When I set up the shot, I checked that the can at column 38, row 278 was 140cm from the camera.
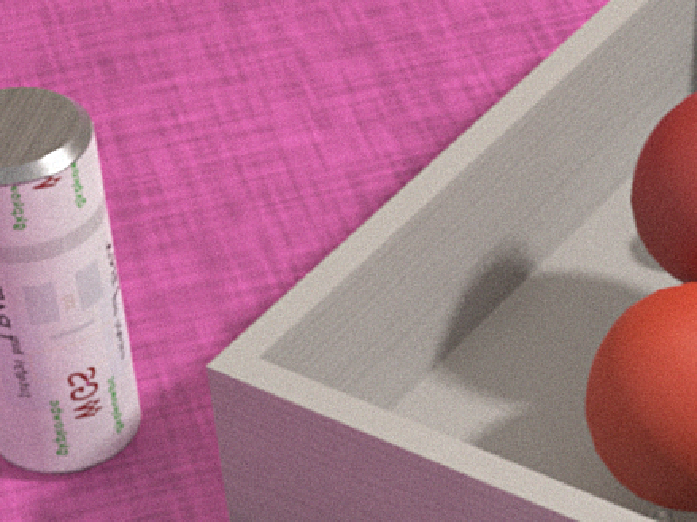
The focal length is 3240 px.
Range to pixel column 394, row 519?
135.5cm

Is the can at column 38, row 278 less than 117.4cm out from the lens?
no

